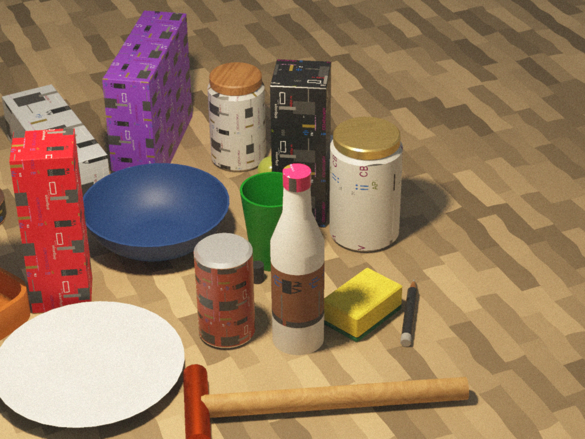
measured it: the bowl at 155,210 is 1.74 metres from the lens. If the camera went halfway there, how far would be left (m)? 0.87 m.
